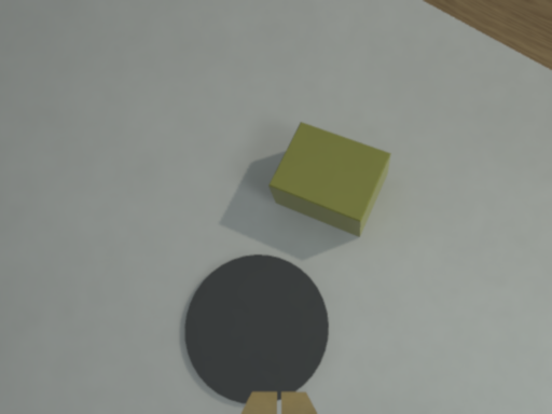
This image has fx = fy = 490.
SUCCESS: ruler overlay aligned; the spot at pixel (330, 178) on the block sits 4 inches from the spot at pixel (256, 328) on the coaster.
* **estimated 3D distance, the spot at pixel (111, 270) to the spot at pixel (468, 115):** 10 inches
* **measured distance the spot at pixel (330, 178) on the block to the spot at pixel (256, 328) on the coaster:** 4 inches
